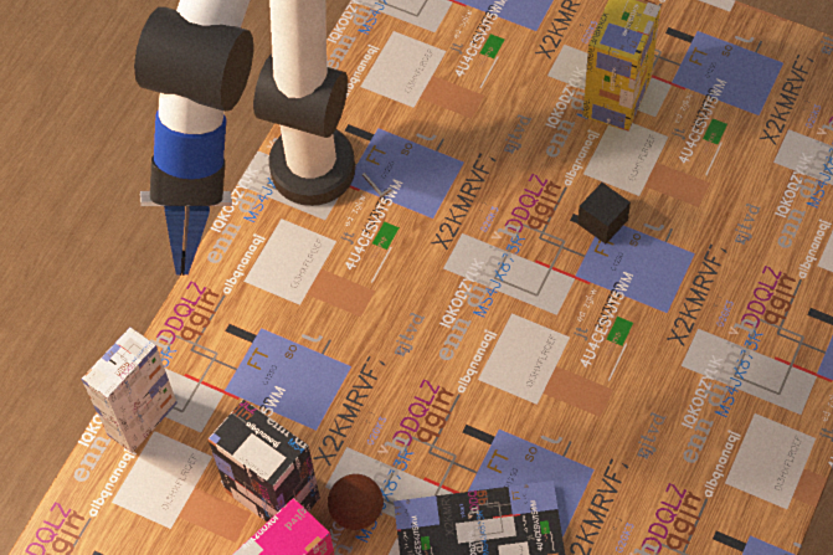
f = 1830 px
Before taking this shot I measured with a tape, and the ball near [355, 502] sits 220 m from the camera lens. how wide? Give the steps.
220 m can't be right, so I'll go by the picture.
Depth ~ 216.5 cm
Endpoints: (328, 502), (382, 502)
Apparent size = 382 - 328 = 54 px
Real size = depth * apparent size / focal length = 216.5 * 54 / 1830 = 6.4 cm
